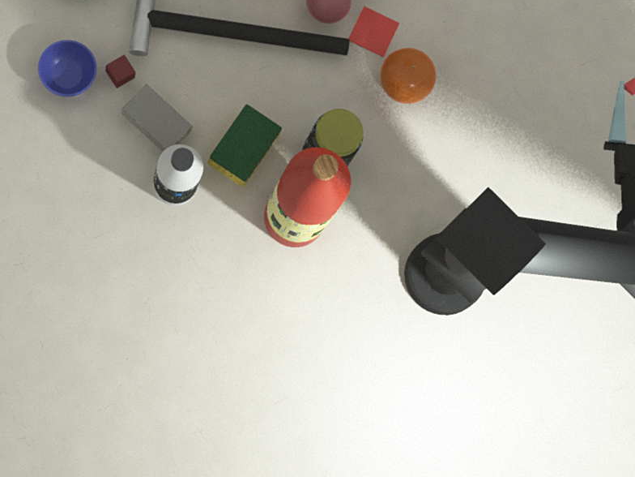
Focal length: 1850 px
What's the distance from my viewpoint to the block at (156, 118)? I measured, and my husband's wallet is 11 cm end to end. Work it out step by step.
Actual size: about 9.2 cm
Endpoints: (133, 98), (180, 141)
Apparent size = sqrt((180 - 133)^2 + (141 - 98)^2) = 64 px
Depth = focal length * actual size / apparent size = 1850 * 9.2 / 64 = 265.9 cm
